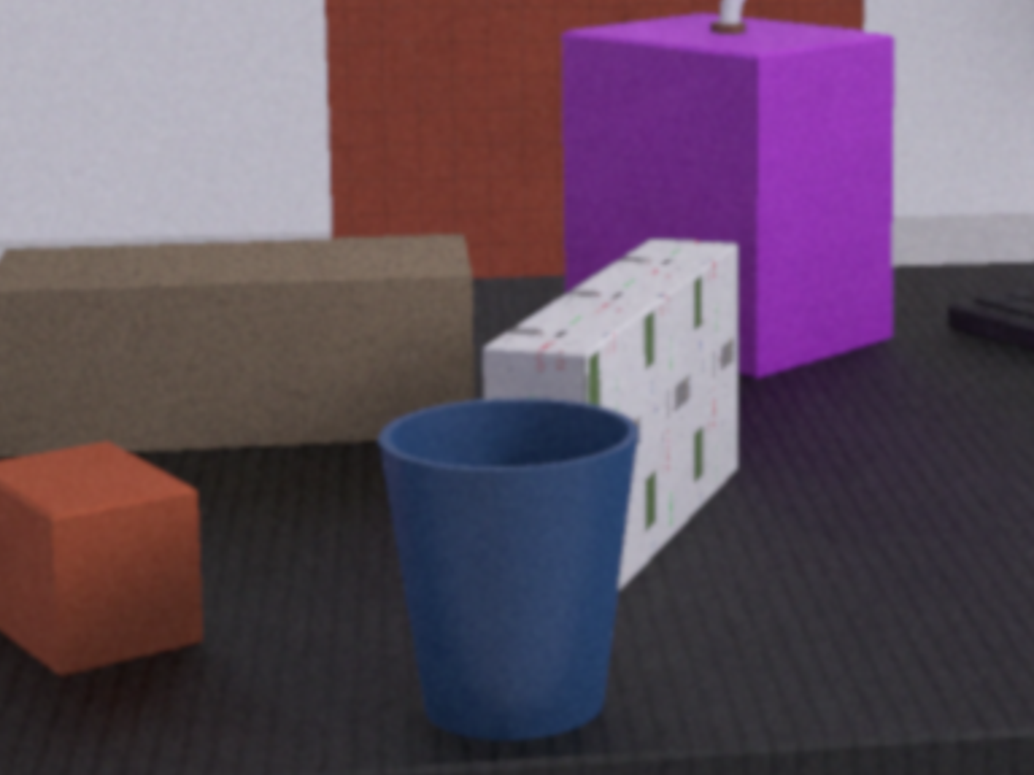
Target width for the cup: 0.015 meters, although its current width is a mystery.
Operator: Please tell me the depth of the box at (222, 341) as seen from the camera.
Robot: ~1.057 meters
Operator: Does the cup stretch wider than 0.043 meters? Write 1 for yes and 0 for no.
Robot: 1
